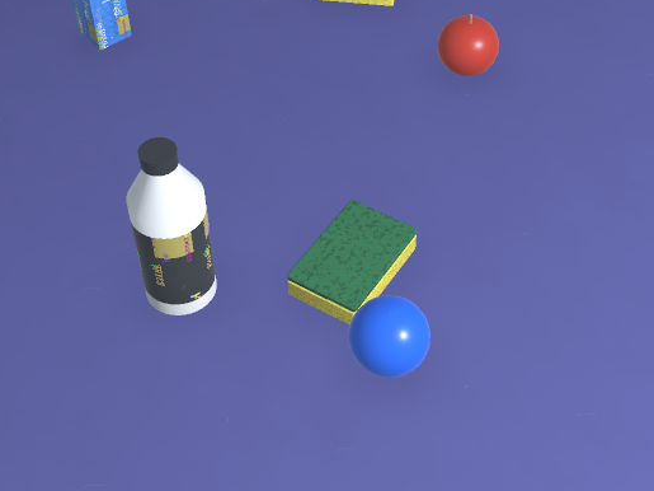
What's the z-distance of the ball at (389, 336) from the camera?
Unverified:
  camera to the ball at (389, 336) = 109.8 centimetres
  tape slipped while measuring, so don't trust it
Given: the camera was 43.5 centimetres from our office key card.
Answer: Roughly 86.2 centimetres from the viewpoint.
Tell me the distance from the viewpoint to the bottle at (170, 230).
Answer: The camera is 87.3 centimetres from the bottle at (170, 230).
